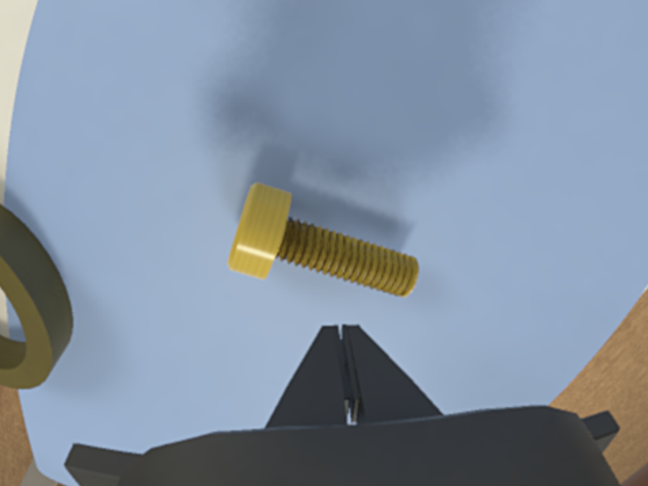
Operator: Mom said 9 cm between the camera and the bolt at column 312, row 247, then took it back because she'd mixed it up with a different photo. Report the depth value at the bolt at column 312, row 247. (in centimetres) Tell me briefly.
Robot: About 12.1cm from the camera.
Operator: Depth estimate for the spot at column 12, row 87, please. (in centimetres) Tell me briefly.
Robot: It's roughly 10.7cm from the lens.
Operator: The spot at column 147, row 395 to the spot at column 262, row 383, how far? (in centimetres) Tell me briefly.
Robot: approx 6.7cm
